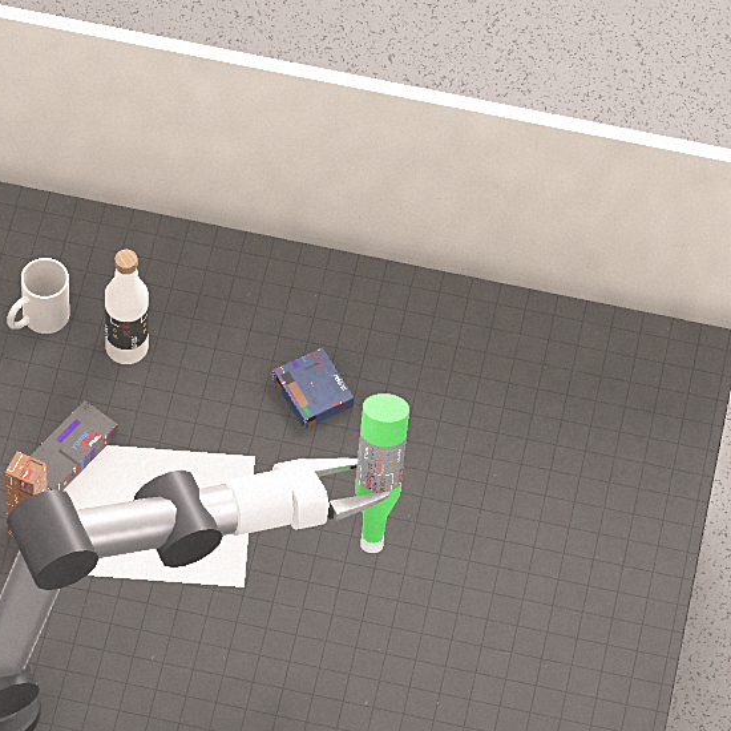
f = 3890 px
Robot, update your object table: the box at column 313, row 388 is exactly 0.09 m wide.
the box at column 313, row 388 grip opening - 0.09 m
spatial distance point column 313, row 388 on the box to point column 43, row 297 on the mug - 0.41 m
